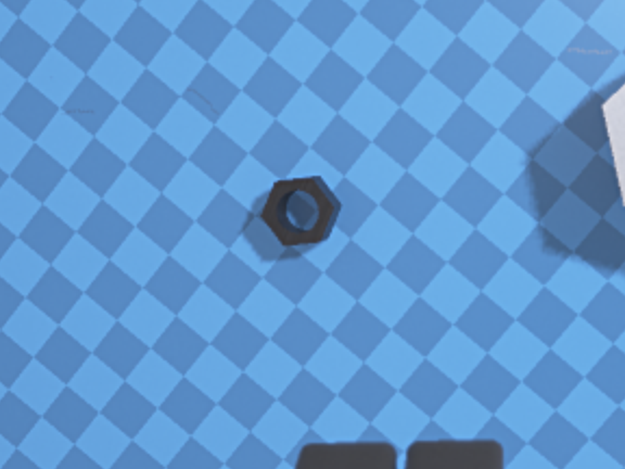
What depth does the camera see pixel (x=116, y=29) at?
roughly 0.23 m
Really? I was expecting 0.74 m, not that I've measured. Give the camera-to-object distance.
roughly 0.23 m
